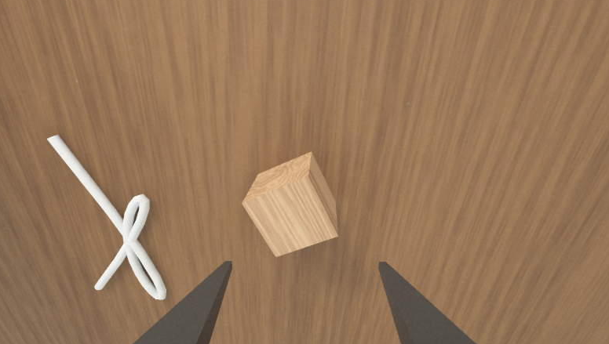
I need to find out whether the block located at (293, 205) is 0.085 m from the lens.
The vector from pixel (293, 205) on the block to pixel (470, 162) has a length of 0.109 m.
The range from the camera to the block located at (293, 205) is 0.133 m.
